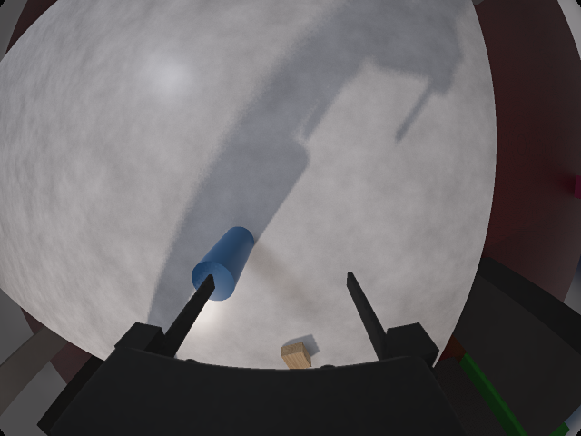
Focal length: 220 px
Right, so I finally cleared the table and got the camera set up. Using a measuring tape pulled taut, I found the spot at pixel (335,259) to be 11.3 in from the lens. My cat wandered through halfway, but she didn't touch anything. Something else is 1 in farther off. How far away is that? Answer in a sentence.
That comes to 12.3 in.
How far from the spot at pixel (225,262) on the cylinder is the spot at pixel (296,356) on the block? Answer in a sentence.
From the spot at pixel (296,356) on the block to the spot at pixel (225,262) on the cylinder it is 8.8 in.
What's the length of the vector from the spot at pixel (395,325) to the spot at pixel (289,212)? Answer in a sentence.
The spot at pixel (395,325) and the spot at pixel (289,212) are 10.3 in apart.
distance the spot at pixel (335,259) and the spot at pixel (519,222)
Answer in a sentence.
The direct distance between the spot at pixel (335,259) and the spot at pixel (519,222) works out to 93.4 in.
